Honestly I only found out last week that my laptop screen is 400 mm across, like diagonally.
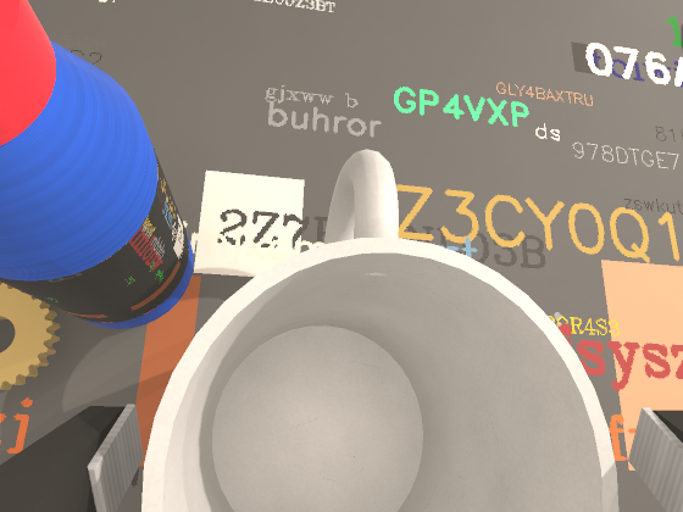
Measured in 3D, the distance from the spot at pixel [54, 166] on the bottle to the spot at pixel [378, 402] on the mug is 131 mm.
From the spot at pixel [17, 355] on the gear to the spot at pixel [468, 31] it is 230 mm.
